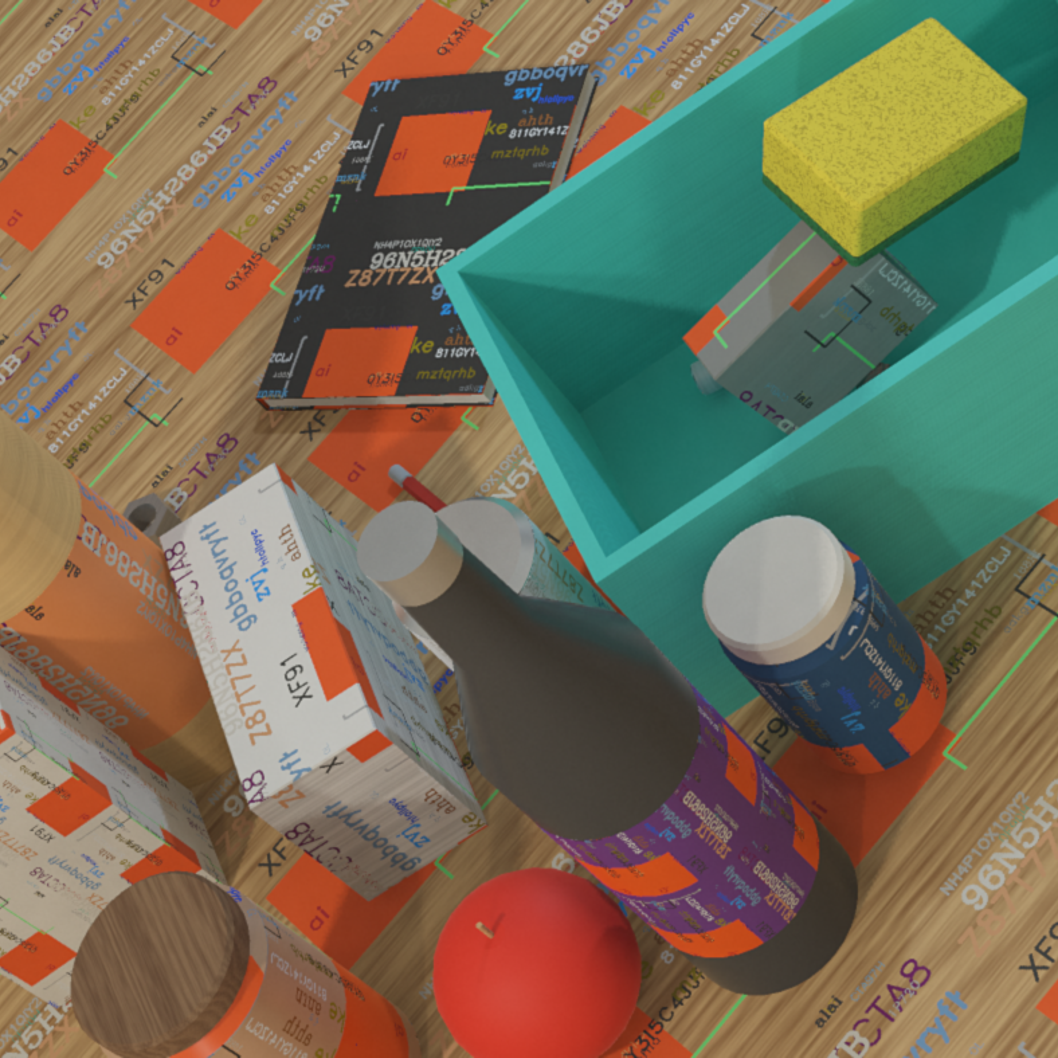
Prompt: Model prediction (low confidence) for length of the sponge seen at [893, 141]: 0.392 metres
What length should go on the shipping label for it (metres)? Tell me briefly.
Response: The span of the sponge seen at [893, 141] along its longest direction is 0.102 metres.

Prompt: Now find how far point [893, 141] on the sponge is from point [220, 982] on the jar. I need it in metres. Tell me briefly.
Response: Going straight from point [220, 982] on the jar to point [893, 141] on the sponge covers 0.426 metres.

